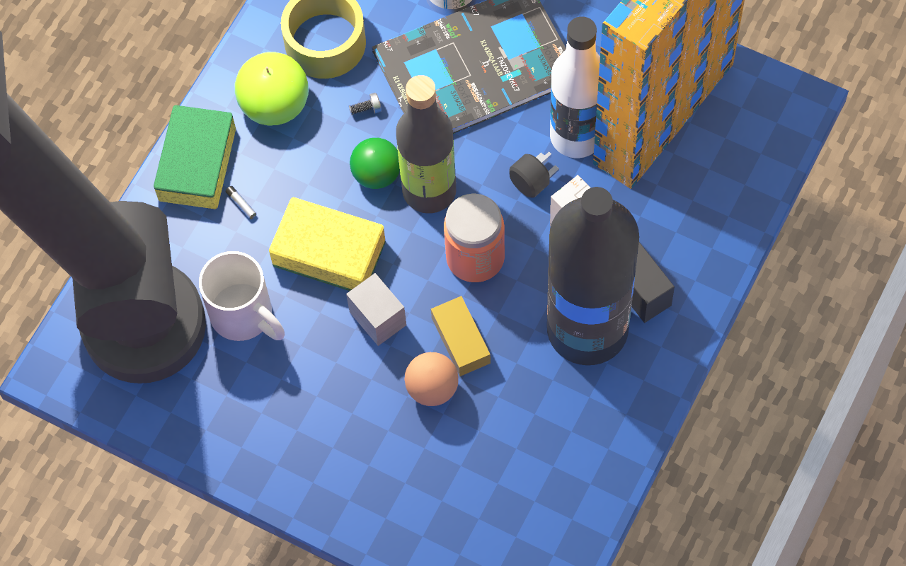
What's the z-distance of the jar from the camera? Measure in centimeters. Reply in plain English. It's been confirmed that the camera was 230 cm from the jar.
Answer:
230 cm from the camera.
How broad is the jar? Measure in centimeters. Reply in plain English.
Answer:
6 cm
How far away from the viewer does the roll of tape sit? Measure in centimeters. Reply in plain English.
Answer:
It's 246 cm away.
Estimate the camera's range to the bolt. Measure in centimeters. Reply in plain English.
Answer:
The depth is 246 cm.
